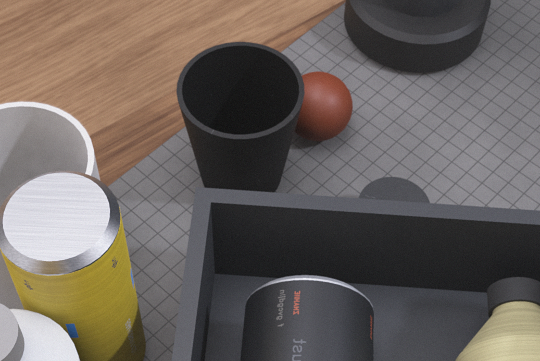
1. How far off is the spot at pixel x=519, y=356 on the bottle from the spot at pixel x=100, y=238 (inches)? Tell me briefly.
Looks like 7.9 in.
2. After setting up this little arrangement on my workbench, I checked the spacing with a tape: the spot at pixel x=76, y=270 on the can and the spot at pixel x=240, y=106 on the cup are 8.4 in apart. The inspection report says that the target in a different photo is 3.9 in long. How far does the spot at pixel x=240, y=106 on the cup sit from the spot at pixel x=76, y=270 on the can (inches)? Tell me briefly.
From what you told me, 8.4 in.
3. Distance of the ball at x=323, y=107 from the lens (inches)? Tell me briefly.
23.4 in.
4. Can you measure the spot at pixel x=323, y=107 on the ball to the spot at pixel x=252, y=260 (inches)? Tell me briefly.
4.3 in
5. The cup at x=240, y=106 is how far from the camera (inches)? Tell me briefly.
23.6 in.
